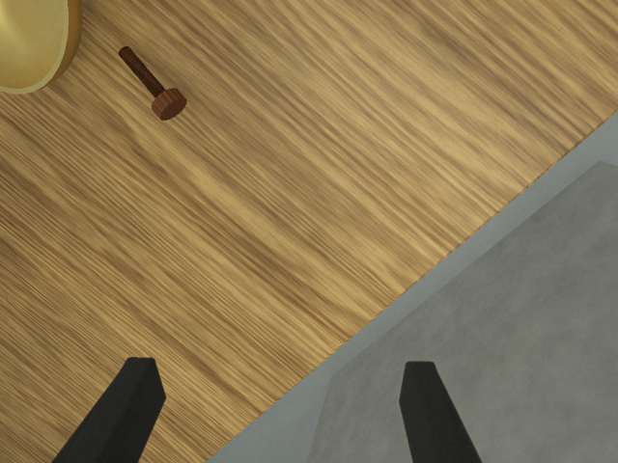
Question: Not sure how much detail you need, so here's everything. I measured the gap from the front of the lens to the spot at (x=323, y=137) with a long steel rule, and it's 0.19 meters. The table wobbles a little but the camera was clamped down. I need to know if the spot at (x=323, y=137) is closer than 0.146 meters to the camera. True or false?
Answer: False.

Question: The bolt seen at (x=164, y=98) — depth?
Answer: 0.189 meters.

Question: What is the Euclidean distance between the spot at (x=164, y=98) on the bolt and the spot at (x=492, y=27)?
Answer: 0.166 meters.

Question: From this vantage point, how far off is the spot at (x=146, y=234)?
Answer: 0.25 meters.

